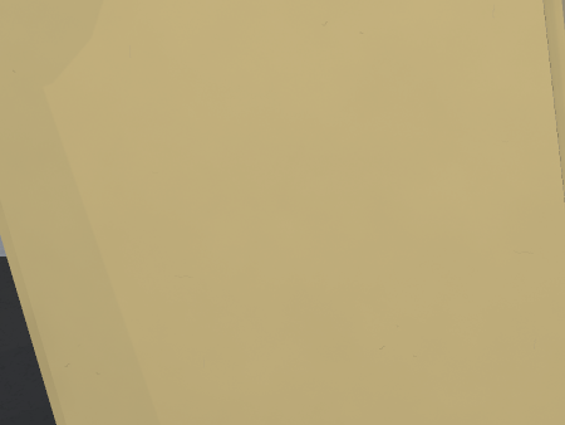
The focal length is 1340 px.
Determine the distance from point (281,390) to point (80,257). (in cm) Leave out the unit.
11.4
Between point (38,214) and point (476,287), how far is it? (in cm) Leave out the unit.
20.4
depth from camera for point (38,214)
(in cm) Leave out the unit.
62.5
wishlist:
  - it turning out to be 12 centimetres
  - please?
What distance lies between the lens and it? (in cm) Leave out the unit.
62.5
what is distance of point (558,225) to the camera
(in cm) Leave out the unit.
57.5
